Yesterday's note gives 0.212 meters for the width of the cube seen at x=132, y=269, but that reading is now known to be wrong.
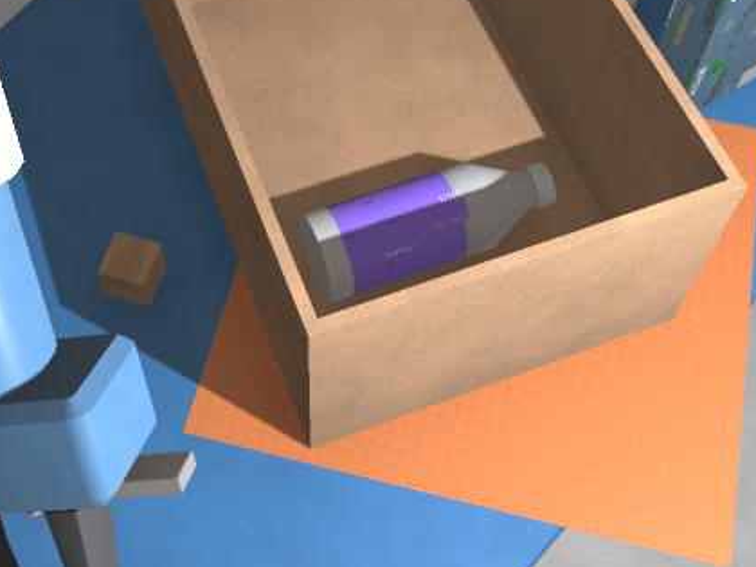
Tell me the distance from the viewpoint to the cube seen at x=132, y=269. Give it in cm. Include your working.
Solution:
Physical size: about 3.9 cm
Endpoints: (103, 260), (160, 276)
Apparent size = sqrt((160 - 103)^2 + (276 - 260)^2) = 59 px
Focal length: about 1220 px
Distance = focal length * physical size / apparent size = 1220 * 3.9 / 59 = 80.6 cm
